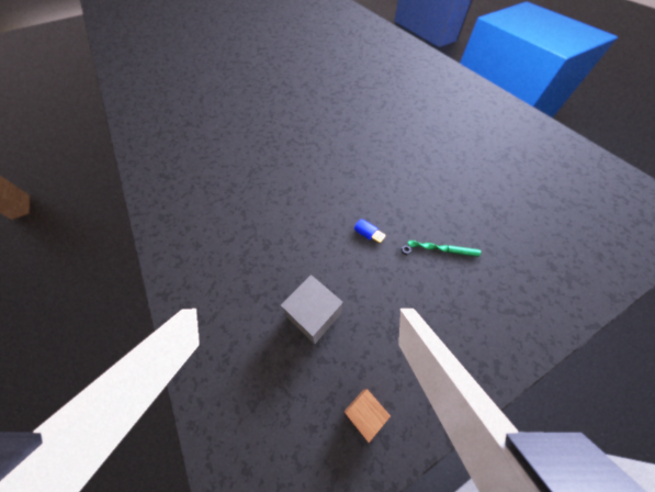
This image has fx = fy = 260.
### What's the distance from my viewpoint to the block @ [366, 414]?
Roughly 0.213 meters.

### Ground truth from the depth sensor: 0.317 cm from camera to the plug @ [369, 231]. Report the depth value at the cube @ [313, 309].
Depth: 0.239 meters.

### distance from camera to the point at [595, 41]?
It's roughly 1.137 meters from the lens.

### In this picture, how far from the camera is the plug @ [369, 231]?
0.317 cm can't be right. It looks like about 0.317 meters.

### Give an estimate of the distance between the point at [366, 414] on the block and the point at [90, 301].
They're about 1.504 meters apart.

